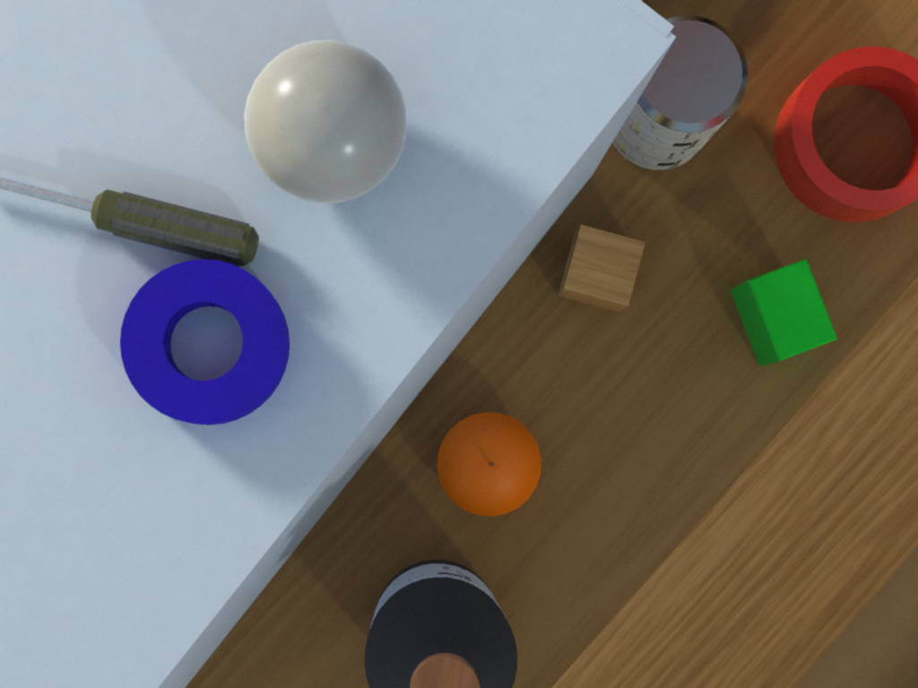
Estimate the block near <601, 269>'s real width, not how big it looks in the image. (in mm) About 42 millimeters.
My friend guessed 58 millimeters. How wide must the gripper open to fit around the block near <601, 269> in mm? About 42 millimeters.
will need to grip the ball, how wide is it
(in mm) About 62 millimeters.
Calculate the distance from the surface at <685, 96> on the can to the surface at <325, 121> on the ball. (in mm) About 329 millimeters.
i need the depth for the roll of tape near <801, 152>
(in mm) About 944 millimeters.
